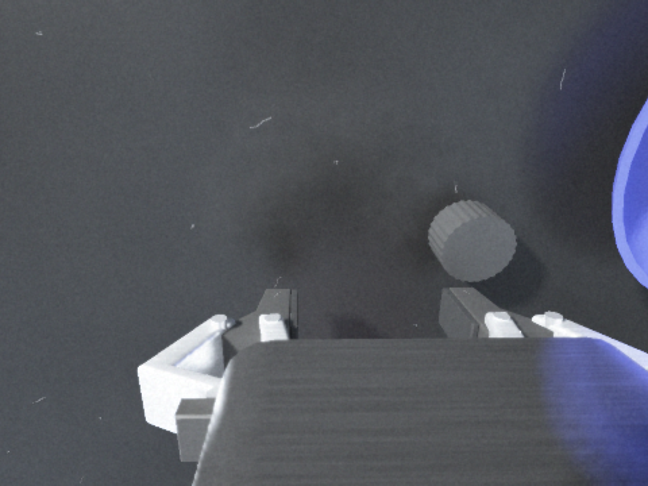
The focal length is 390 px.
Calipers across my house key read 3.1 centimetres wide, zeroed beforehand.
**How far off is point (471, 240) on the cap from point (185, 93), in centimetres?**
10.4 cm

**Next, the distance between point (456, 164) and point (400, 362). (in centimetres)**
8.9 cm

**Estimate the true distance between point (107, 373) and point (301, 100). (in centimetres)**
14.4 cm

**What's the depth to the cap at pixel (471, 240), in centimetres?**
13.2 cm

